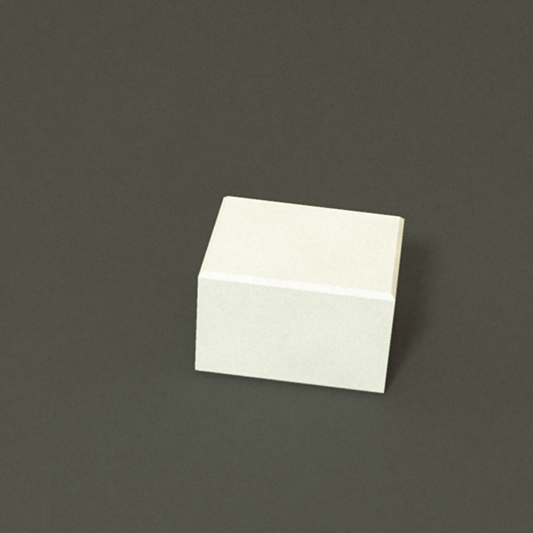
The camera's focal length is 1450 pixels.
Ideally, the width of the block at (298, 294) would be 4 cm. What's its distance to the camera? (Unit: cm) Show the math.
Real size ≈ 4.5 cm
Opposite edges: (198, 282), (393, 305)
Size in the image = √((393 − 198)² + (305 − 282)²) = 196 px
Distance from the camera = focal length × real size ÷ size in the image = 1450 × 4.5 ÷ 196 = 33.3 cm
